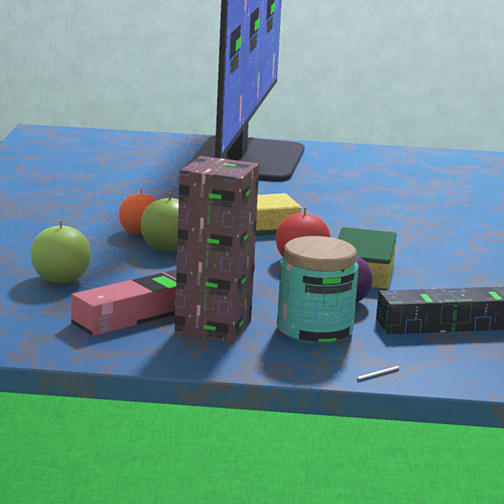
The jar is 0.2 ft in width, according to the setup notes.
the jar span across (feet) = 0.2
